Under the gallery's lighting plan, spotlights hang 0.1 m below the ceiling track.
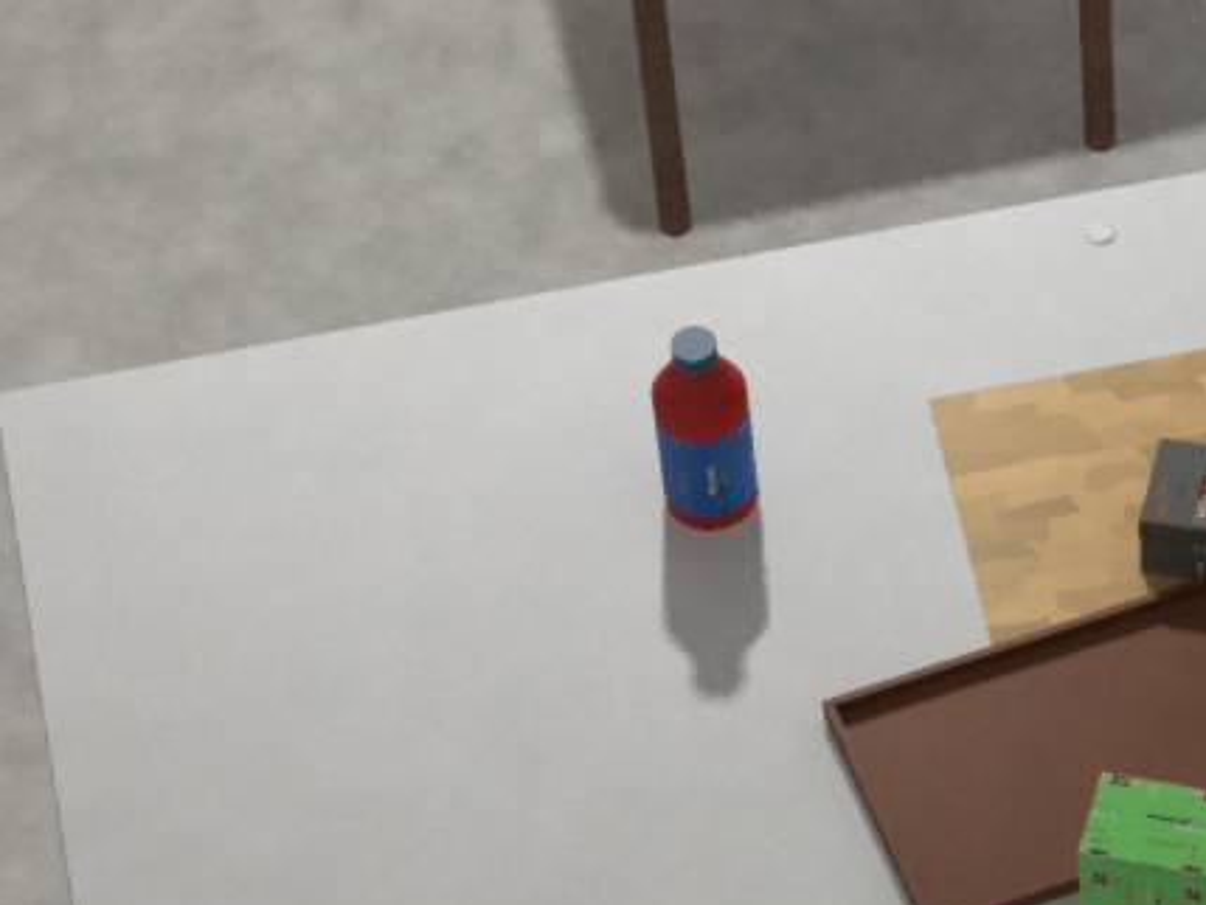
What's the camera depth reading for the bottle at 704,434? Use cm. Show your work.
Actual size ≈ 6.0 cm
Edges: (655, 433), (747, 423)
Apparent size = √((747 − 655)² + (433 − 423)²) = 93 px
Focal length ≈ 6250 px
Distance from the camera = focal length × actual size / apparent size = 6250 × 6.0 / 93 = 403.2 cm
